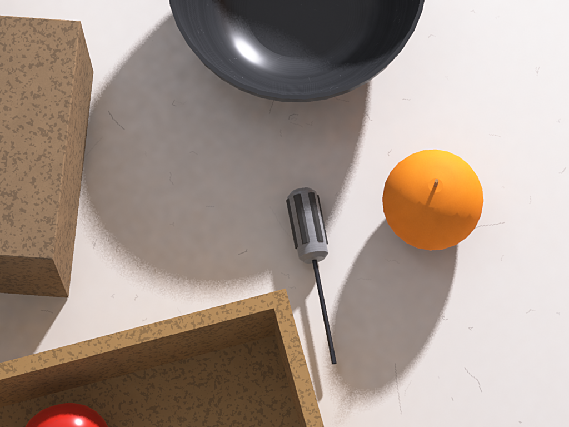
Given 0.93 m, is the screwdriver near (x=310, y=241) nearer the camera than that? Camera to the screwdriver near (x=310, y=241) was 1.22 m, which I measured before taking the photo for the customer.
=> nope
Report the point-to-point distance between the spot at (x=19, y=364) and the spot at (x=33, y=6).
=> around 0.25 m
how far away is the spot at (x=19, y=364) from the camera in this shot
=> around 1.15 m
